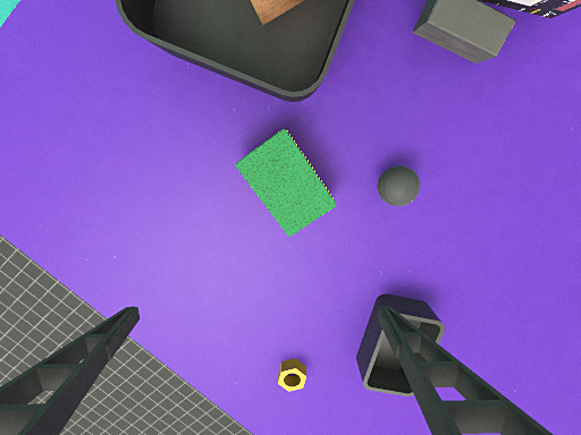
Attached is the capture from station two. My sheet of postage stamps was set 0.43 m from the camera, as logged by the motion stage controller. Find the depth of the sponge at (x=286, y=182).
0.278 m from the camera.
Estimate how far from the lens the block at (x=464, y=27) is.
Close to 0.249 m.
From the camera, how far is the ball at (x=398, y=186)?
That's 0.282 m.
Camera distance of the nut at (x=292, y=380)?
The depth is 0.388 m.
